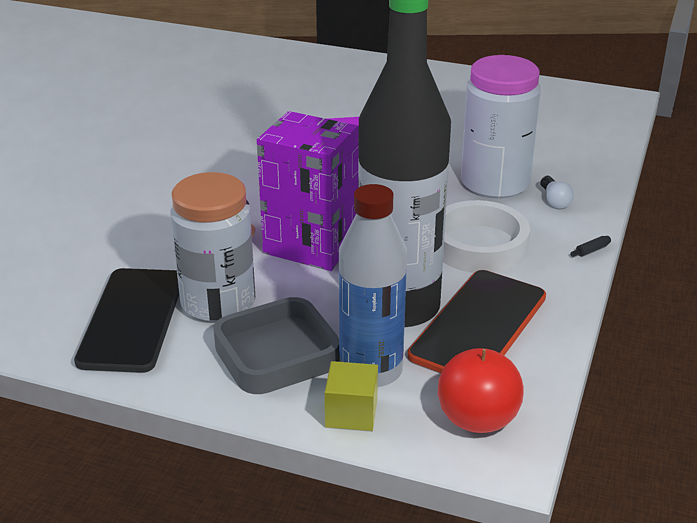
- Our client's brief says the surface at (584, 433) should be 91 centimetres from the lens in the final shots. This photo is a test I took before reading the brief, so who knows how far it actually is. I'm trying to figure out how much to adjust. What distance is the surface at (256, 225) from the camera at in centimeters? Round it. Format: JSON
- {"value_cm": 109}
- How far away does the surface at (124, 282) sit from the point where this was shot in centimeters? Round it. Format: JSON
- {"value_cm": 100}
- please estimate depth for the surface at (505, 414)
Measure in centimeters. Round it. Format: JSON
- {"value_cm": 81}
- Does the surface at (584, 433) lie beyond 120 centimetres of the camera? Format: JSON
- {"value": true}
